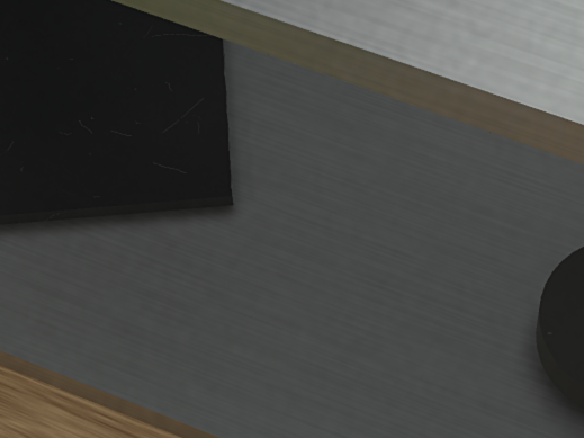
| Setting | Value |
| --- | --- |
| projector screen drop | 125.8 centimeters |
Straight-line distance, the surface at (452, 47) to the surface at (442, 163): 32.8 centimeters.
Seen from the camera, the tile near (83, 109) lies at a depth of 76.9 centimeters.
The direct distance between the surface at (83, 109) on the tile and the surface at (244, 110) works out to 6.5 centimeters.
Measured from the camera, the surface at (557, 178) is 75.2 centimeters away.
